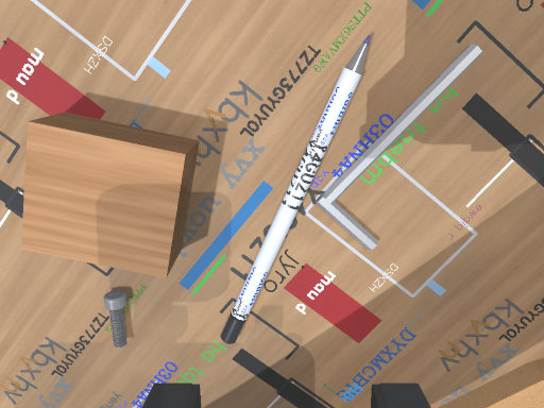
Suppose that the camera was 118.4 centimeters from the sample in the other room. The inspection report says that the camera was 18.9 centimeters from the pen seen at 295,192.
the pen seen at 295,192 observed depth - 18.9 centimeters
